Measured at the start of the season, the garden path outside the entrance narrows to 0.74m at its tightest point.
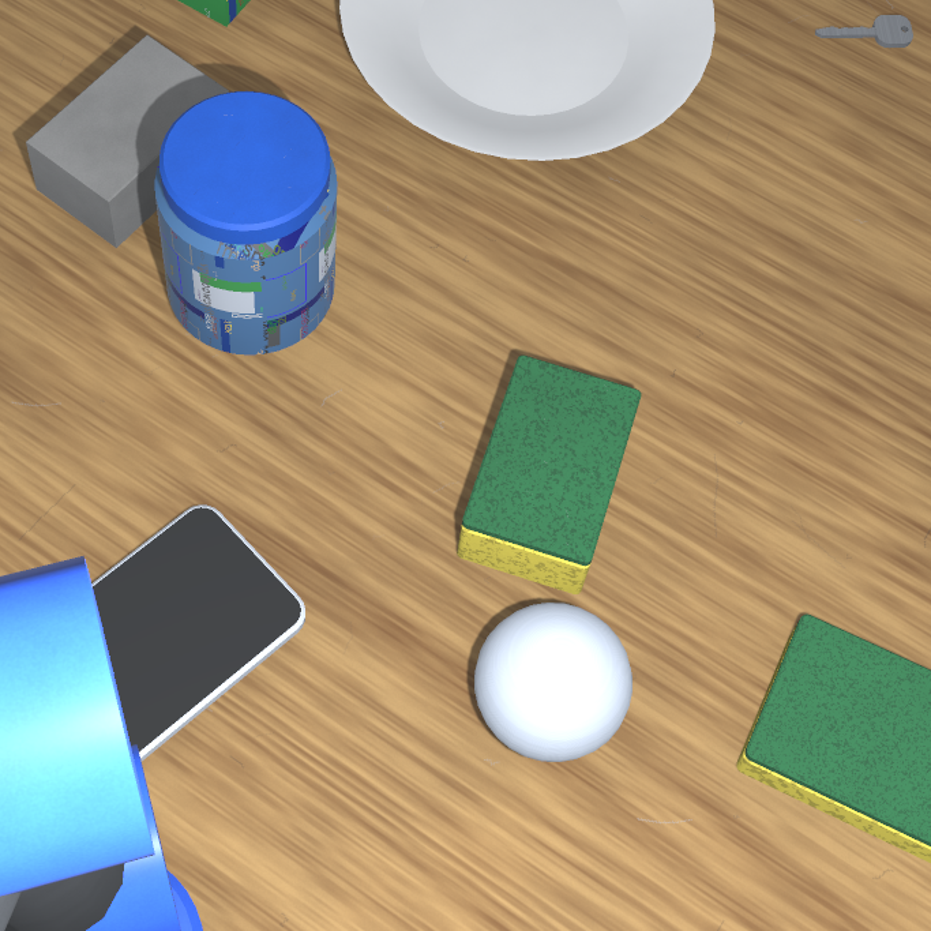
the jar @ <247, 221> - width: 0.08m.
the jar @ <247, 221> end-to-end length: 0.13m.
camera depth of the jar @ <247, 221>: 0.8m.
